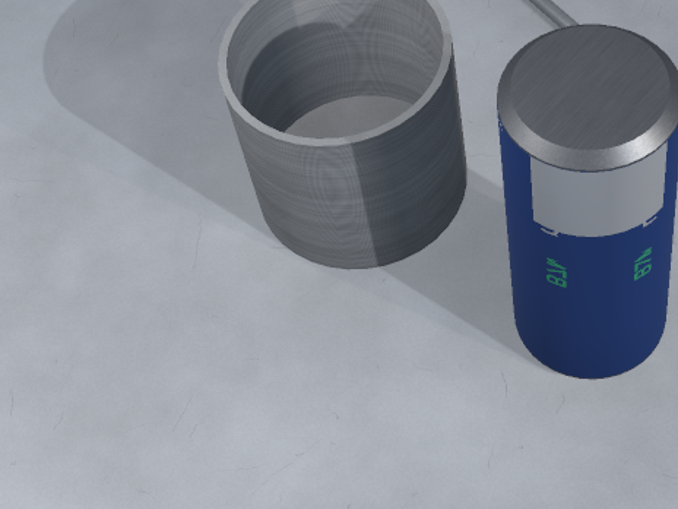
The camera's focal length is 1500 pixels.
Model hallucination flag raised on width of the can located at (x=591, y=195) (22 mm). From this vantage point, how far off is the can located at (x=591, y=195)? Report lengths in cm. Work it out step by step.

Real size ≈ 5.1 cm
Opposite edges: (504, 201), (675, 201)
Apparent size = 675 - 504 = 171 px
Depth = focal length × real size / apparent size = 1500 × 5.1 / 171 = 44.7 cm
